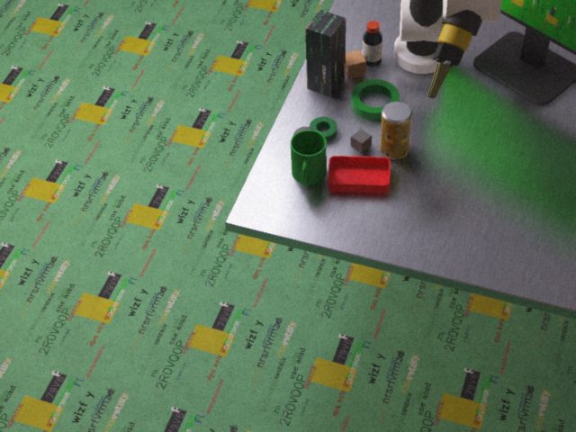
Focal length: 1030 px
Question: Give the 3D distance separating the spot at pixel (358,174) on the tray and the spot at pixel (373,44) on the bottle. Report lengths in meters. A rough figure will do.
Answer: 0.4

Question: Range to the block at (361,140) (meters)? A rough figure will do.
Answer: 2.3

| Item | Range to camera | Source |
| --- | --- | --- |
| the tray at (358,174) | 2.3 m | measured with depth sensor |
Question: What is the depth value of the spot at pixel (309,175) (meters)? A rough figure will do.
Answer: 2.3

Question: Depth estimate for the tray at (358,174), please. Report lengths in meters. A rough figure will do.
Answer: 2.3

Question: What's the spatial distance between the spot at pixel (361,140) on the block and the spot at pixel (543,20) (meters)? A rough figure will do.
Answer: 0.5

